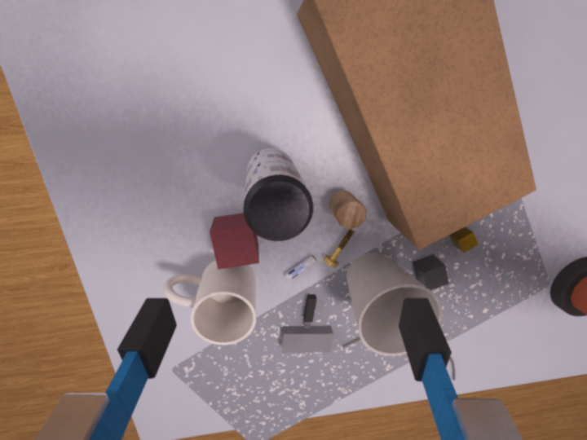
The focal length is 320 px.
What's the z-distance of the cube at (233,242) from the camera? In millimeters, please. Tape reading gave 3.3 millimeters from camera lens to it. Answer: It looks closer to 341 millimeters, so I'd double-check that 3.3 millimeters.
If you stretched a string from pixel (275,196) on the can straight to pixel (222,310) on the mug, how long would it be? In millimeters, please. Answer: 222 millimeters
